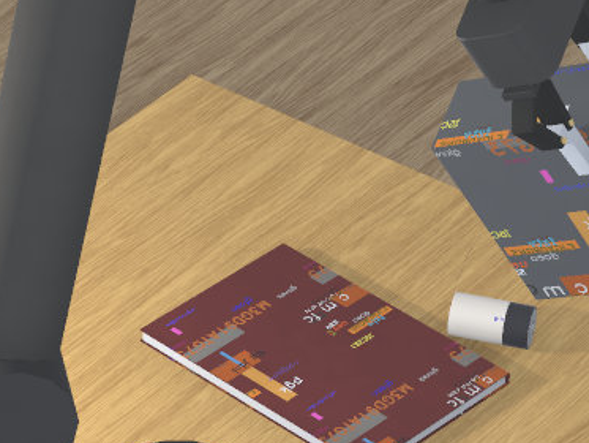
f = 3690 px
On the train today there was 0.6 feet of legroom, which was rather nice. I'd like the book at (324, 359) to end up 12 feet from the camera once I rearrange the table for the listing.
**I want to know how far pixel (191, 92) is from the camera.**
10 feet.

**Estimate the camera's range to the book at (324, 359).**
9 feet.

